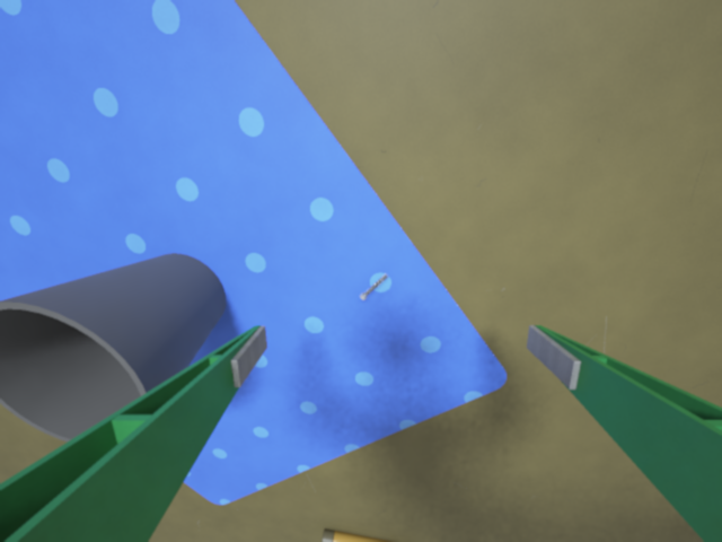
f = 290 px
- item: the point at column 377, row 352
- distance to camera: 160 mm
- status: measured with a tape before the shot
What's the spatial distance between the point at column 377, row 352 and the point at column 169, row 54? about 159 mm
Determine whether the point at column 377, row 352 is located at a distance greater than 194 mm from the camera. no
